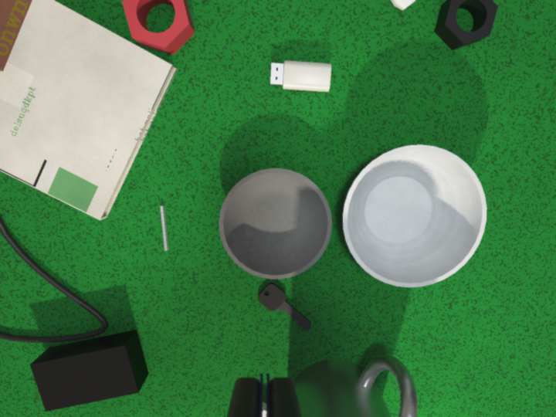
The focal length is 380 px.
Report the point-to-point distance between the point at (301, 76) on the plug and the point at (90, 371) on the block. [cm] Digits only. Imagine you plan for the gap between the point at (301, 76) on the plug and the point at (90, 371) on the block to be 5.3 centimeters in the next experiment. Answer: 26.3
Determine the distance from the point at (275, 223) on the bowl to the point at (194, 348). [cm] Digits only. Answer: 12.2
